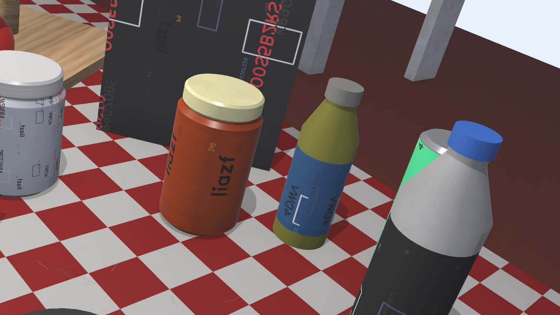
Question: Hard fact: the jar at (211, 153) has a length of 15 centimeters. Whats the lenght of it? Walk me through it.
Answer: True size: about 15.0 cm (given)
Answer: 15.0 cm
